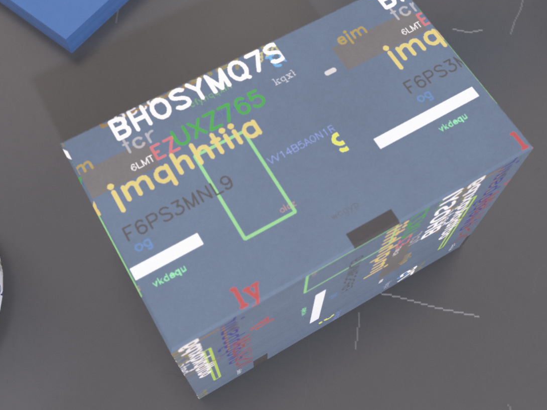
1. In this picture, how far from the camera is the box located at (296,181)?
19.2 centimeters
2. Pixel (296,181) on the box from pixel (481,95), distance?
5.9 centimeters
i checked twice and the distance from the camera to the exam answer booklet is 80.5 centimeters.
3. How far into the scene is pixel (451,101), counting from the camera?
20.2 centimeters
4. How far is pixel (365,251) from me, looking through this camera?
19.3 centimeters
